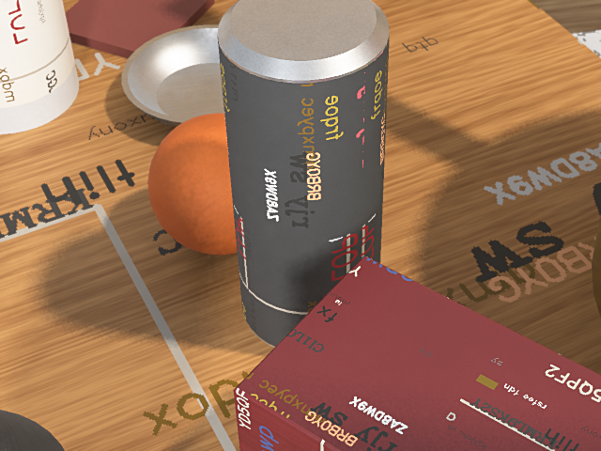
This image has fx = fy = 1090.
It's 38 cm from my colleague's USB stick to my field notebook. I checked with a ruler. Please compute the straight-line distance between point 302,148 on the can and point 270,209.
approx. 3 cm

